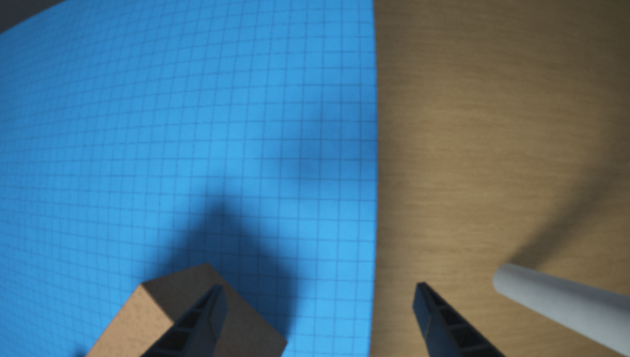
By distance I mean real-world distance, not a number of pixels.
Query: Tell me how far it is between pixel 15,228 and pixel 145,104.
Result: ~25.1 centimetres
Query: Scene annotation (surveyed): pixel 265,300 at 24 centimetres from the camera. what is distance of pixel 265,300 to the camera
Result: 24 centimetres
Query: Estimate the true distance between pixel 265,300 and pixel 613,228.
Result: ~116.5 centimetres
